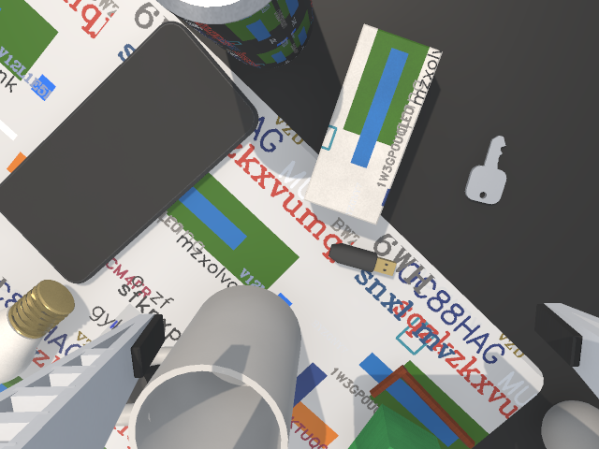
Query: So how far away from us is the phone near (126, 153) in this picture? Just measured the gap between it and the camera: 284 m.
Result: 284 m can't be right. It looks like about 284 millimetres.
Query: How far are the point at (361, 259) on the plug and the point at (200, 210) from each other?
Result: 101 millimetres or so.
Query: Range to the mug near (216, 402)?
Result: 290 millimetres from the camera.
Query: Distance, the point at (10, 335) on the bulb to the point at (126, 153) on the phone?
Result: My estimate is 123 millimetres.
